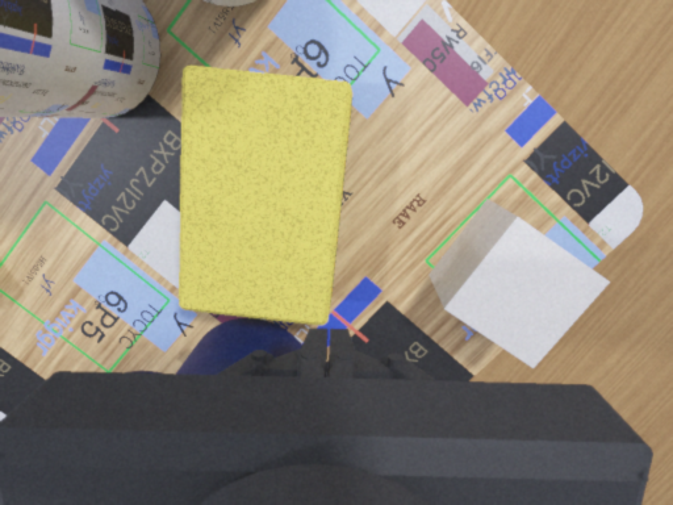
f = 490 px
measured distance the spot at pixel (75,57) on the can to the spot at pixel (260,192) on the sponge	0.083 m
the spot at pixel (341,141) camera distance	0.205 m
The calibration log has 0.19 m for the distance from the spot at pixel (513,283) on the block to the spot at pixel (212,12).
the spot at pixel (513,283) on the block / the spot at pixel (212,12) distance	0.19 m
